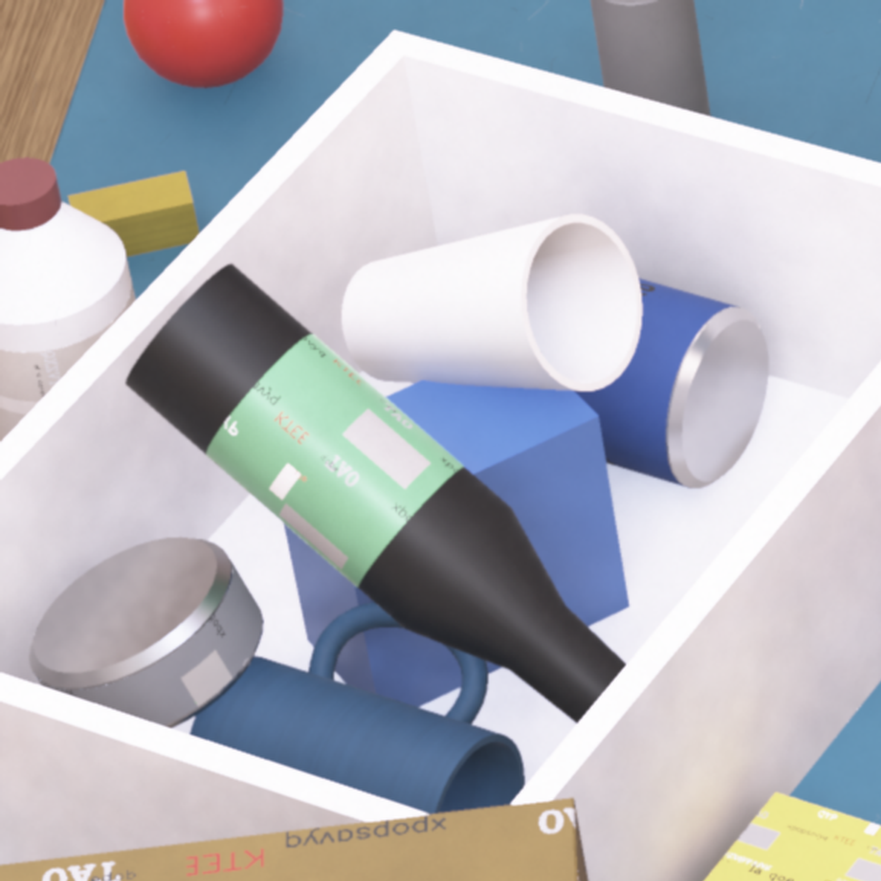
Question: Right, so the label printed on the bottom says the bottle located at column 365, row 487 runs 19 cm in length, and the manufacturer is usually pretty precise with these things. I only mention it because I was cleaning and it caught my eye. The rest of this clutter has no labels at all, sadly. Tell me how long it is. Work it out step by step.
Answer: True size ≈ 19.0 cm (given)
No estimate is needed, so the answer is 19.0 cm.
